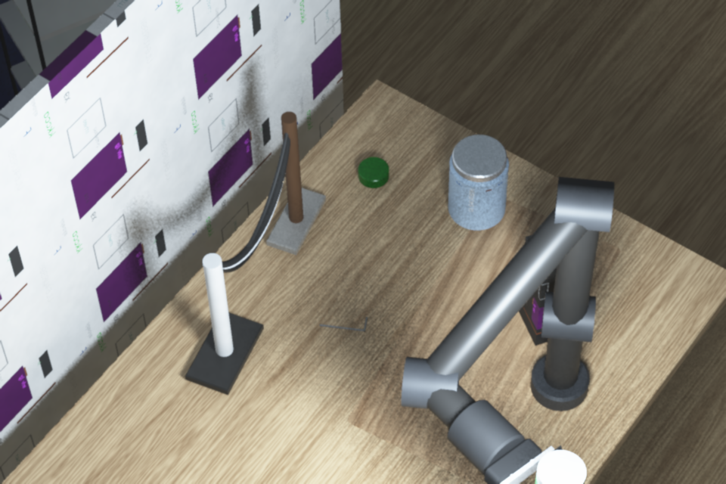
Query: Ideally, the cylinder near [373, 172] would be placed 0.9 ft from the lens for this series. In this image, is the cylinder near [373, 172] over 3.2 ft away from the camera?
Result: Yes.
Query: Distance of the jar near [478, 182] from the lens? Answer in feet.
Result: Approx. 9.5 ft.
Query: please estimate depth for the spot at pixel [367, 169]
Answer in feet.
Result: Approx. 10 ft.
